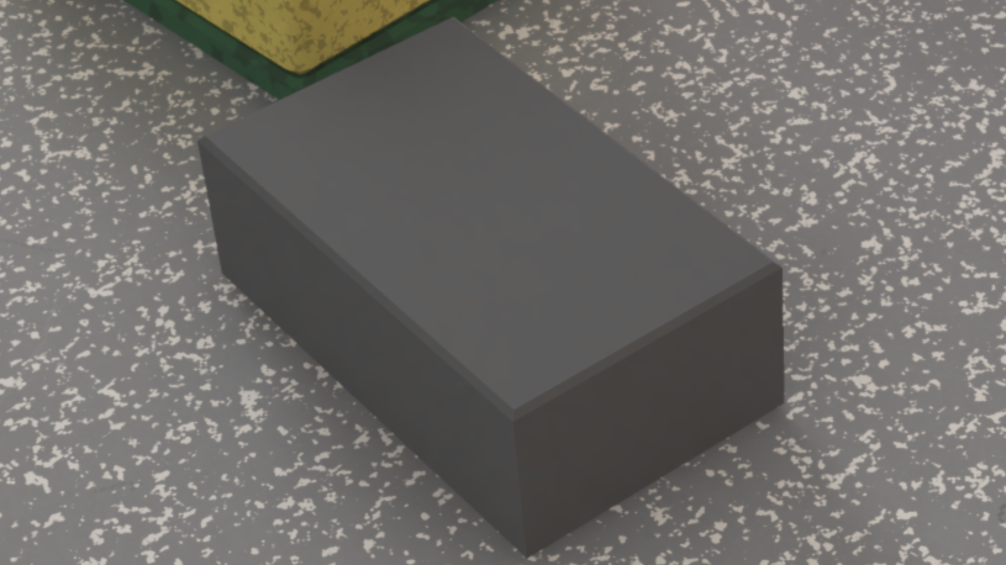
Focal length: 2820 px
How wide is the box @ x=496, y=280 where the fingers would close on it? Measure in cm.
approximately 4.5 cm
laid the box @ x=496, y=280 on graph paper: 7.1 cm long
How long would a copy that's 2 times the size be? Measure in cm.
14.2 cm
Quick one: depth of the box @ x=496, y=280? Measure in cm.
approximately 33.4 cm
